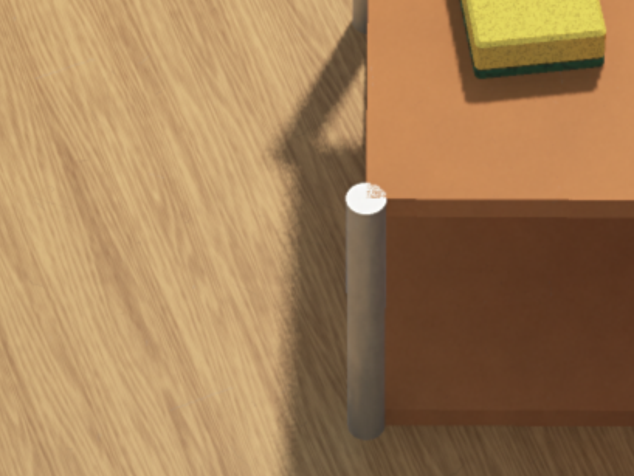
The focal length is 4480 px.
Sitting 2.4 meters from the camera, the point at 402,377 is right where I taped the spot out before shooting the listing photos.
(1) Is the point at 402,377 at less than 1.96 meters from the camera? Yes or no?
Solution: No.
